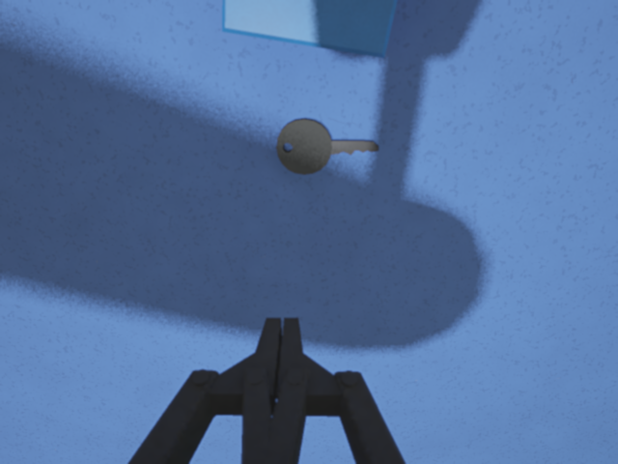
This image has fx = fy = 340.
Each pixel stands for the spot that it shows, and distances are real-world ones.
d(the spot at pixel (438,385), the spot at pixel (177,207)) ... 0.19 meters
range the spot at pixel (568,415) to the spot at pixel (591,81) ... 0.216 meters
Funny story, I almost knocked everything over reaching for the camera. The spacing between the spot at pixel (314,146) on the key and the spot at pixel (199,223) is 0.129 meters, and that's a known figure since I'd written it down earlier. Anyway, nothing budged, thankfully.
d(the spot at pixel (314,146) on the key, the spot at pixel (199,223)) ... 0.129 meters
